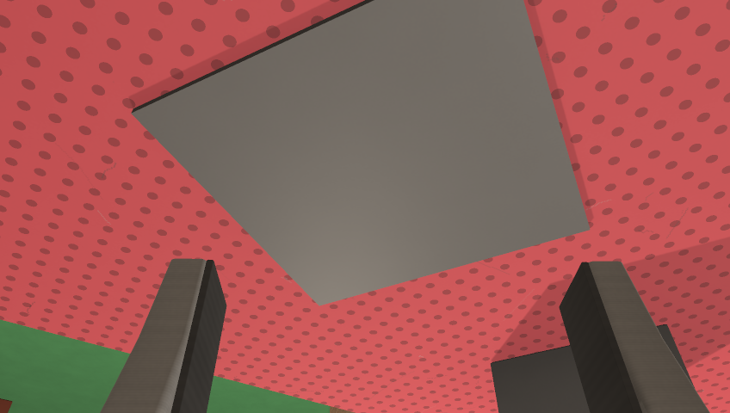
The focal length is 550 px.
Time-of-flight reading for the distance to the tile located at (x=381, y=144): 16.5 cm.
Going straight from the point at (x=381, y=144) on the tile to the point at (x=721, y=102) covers 9.7 cm.
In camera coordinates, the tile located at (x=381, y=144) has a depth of 16.5 cm.
